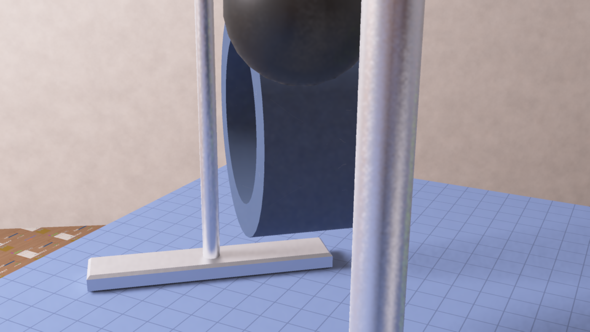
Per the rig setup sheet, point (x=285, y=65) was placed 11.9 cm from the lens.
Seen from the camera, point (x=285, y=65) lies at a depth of 11.9 cm.
